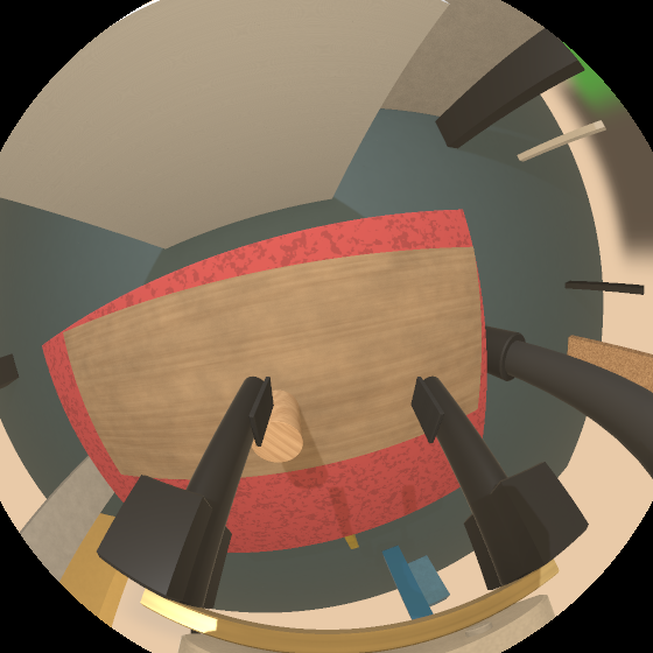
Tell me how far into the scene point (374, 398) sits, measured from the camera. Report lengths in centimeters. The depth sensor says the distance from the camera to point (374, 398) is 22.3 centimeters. 22.3 centimeters
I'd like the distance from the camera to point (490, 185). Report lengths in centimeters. 80.6 centimeters
